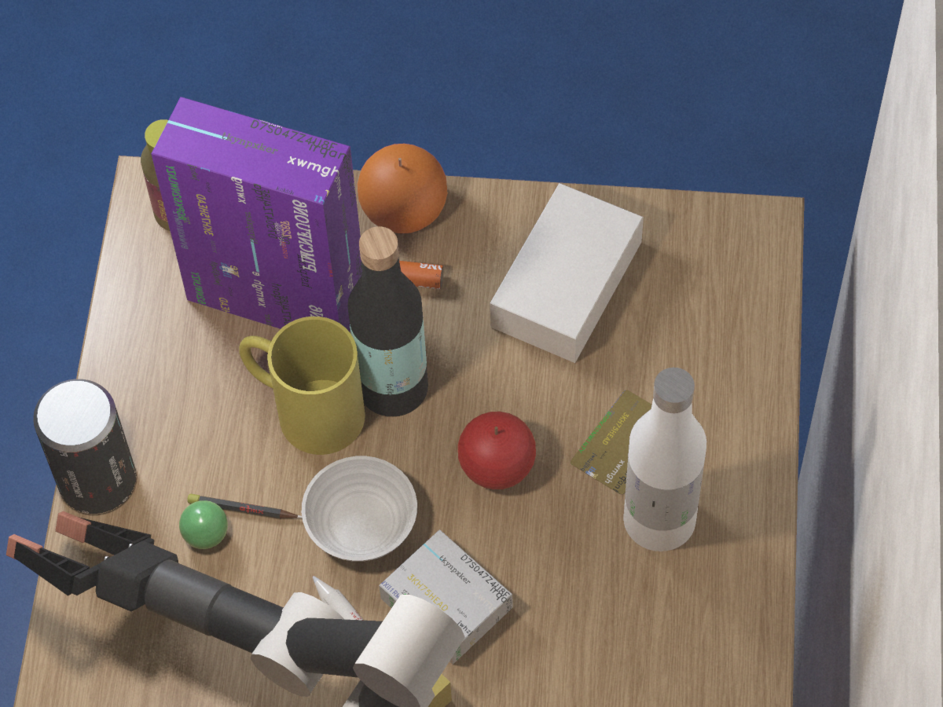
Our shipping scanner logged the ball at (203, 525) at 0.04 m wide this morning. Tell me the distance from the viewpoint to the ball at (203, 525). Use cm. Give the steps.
Real span ≈ 4.0 cm, as given
Endpoints: (179, 524), (227, 524)
Span in the image = 227 - 179 = 48 px
Focal length ≈ 2400 px
Distance = focal length · real span / span in the image = 2400 · 4.0 / 48 = 200.0 cm
